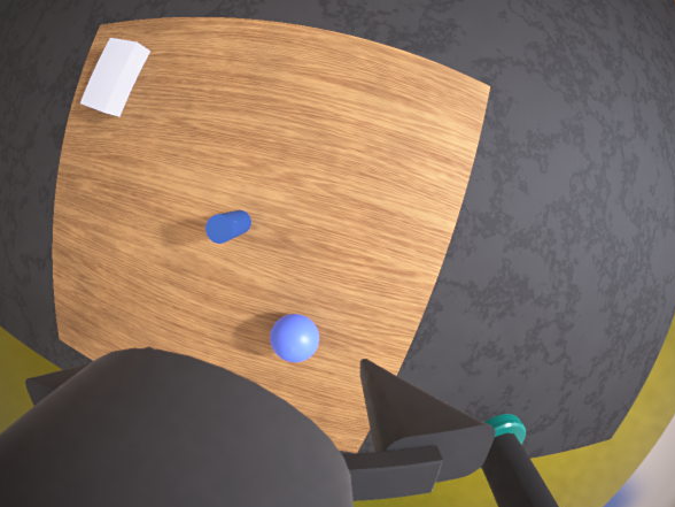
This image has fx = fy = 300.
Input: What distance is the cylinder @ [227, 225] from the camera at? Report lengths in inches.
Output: Approx. 7.9 in
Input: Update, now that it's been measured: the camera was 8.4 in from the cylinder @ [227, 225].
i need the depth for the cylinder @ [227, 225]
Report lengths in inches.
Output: 8.4 in
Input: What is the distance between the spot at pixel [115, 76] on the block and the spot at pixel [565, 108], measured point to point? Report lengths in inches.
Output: Approx. 19.1 in
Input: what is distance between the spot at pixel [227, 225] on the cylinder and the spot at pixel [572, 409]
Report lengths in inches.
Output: Approx. 21.5 in
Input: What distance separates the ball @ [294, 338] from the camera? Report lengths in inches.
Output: Approx. 9.5 in
